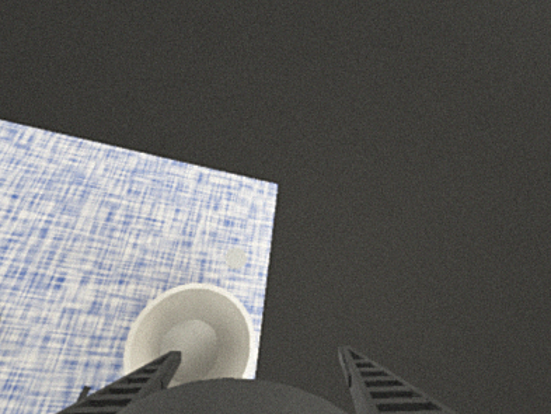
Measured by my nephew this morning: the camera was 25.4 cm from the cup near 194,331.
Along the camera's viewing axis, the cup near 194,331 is 25.4 cm out.
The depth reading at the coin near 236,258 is 28.9 cm.
